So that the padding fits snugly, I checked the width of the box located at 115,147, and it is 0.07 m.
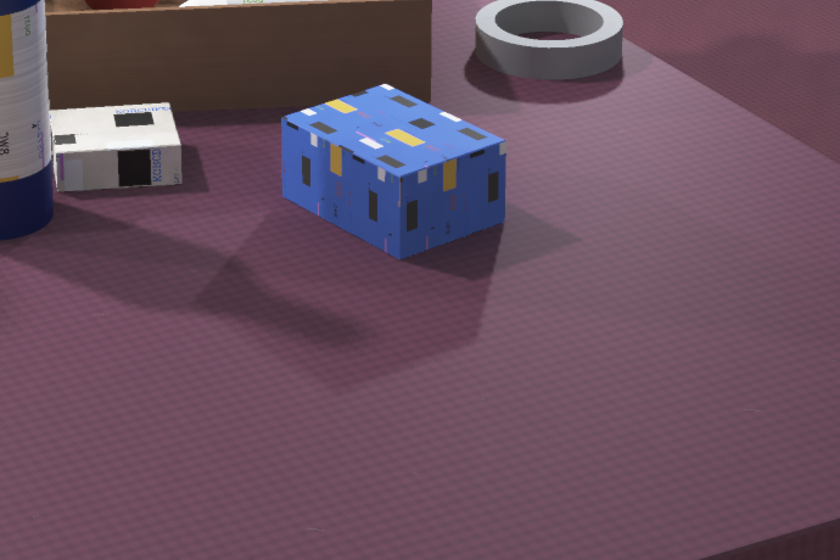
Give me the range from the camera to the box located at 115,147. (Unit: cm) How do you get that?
Actual size = 7.0 cm, as given
Edge pixels: (51, 151), (178, 143)
Size in pixels = sqrt((178 - 51)**2 + (151 - 143)**2) = 127 px
Focal length ~ 2930 px
Depth = focal length * actual size / size in pixels = 2930 * 7.0 / 127 = 161.5 cm
